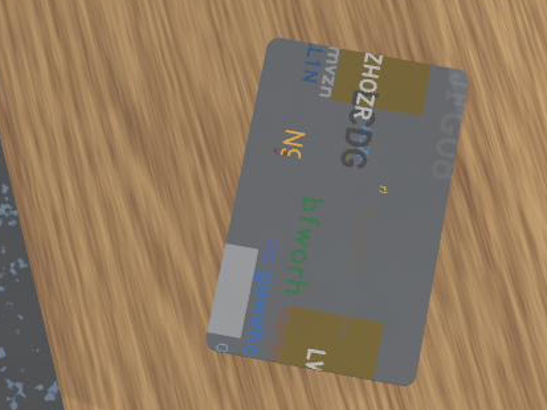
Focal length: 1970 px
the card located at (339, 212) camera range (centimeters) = 50.9
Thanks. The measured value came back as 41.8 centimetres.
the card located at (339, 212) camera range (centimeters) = 41.8
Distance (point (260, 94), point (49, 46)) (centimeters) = 4.7
